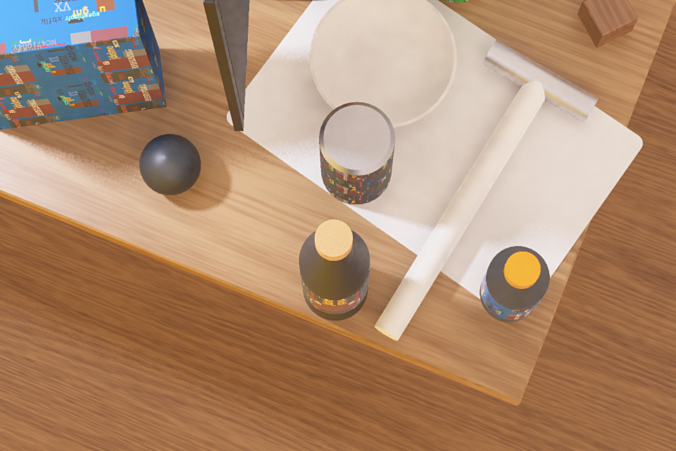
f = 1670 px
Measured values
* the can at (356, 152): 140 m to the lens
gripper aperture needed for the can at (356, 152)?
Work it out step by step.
140 m can't be right, so I'll go by the picture.
Distance ≈ 144.4 cm
Endpoints: (320, 153), (393, 153)
Size in the image = 393 − 320 = 73 px
Physical size = distance × size in the image ÷ focal length = 144.4 × 73 ÷ 1670 = 6.3 cm
